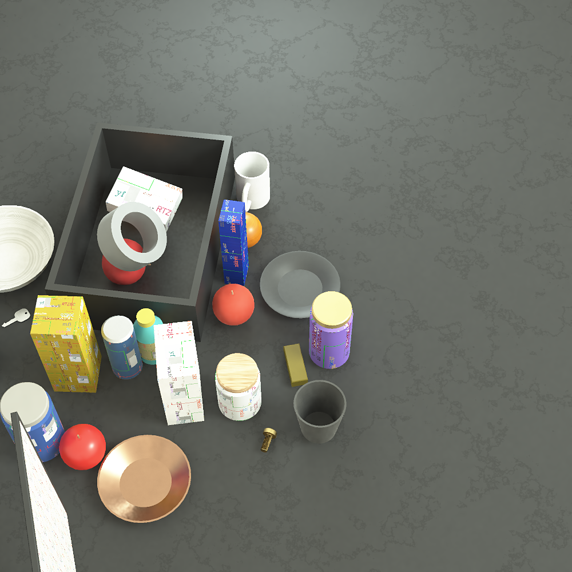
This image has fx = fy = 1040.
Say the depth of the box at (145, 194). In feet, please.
6.2 feet
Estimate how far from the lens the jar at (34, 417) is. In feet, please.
5.3 feet
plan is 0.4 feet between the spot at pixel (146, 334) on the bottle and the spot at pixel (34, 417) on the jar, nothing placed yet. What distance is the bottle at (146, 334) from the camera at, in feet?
5.7 feet
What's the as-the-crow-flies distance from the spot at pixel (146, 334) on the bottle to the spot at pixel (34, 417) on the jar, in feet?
0.8 feet
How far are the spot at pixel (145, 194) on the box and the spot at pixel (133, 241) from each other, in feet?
0.3 feet
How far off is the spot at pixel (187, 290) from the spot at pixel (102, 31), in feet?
2.3 feet
